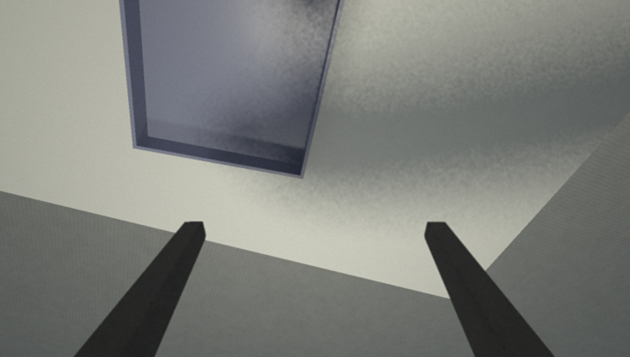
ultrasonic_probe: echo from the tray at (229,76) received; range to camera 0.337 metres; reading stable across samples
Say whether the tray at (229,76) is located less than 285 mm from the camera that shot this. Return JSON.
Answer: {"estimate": false}
